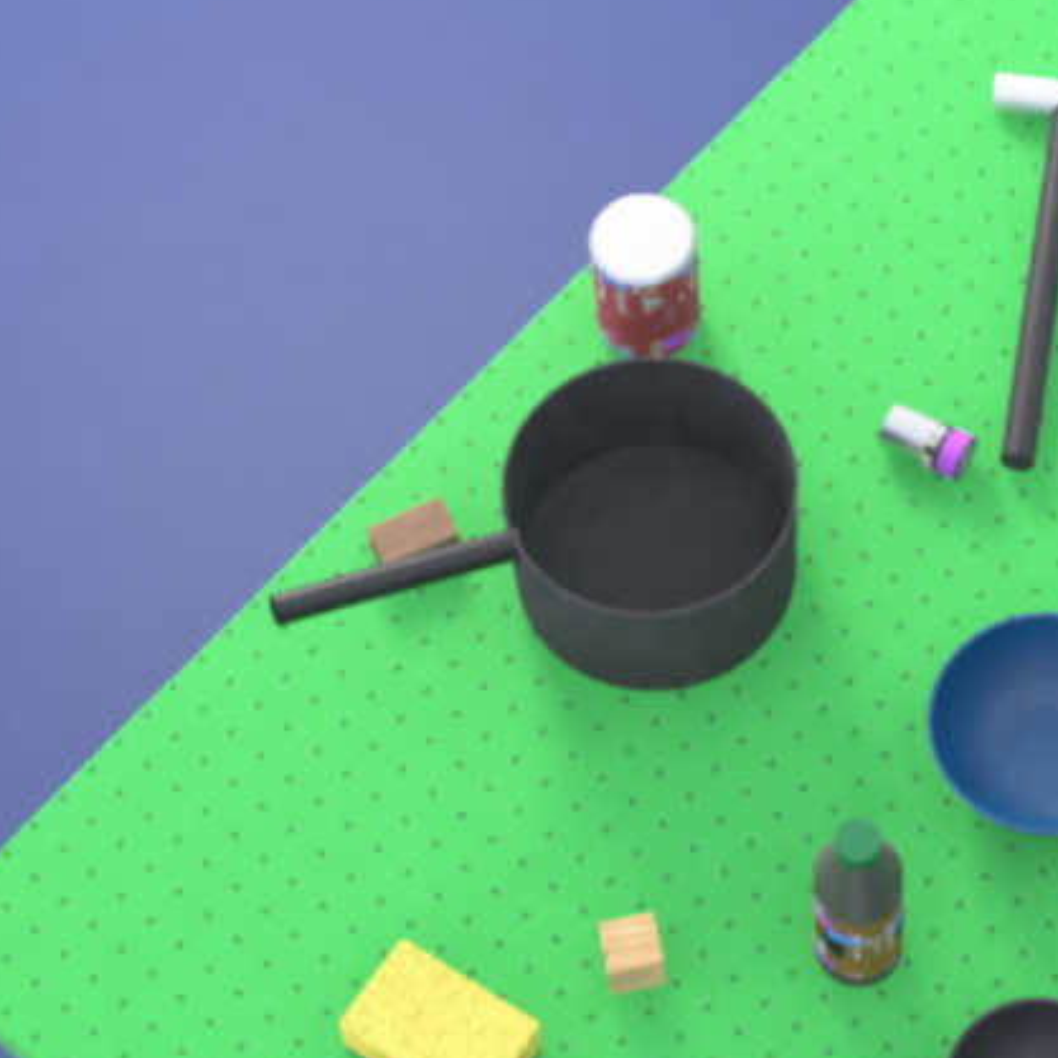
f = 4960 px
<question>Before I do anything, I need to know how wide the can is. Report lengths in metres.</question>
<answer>0.07 m</answer>
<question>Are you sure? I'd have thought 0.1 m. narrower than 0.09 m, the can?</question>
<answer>Yes</answer>
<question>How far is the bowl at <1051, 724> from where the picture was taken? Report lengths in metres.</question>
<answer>3.34 m</answer>
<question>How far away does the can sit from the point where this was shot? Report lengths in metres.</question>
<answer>3.41 m</answer>
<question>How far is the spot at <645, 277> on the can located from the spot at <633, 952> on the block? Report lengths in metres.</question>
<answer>0.48 m</answer>
